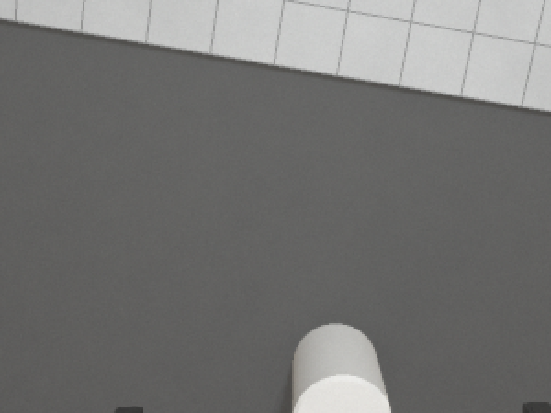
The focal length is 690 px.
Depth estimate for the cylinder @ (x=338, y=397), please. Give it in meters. 0.18 meters.
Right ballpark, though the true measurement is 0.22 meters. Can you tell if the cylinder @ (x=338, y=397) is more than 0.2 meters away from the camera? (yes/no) Yes.
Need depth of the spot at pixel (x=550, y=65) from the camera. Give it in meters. 0.24 meters.
